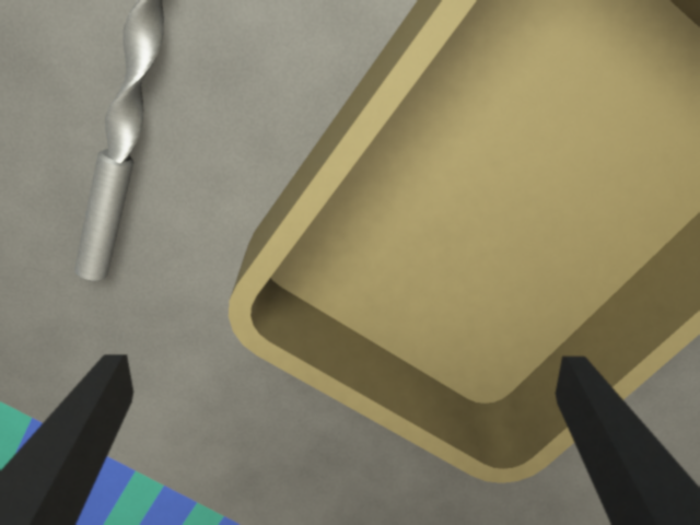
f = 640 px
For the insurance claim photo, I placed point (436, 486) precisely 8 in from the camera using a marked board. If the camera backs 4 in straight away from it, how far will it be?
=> 12 in.
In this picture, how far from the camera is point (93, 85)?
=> 6 in.
